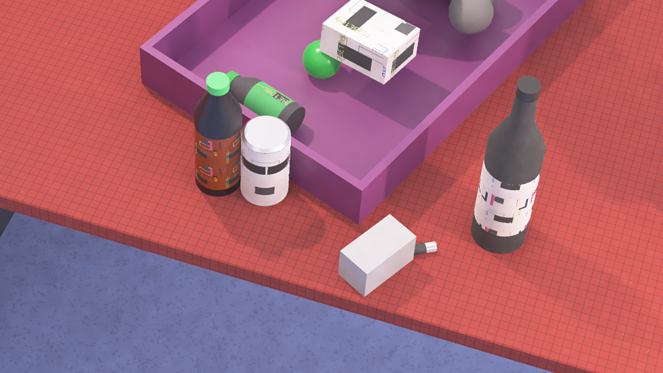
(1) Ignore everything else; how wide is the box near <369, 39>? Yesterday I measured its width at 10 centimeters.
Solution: 10 centimeters
